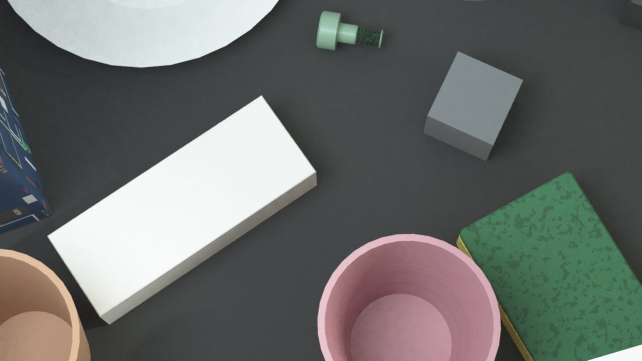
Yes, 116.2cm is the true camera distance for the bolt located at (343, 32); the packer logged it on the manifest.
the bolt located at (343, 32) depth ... 116.2cm
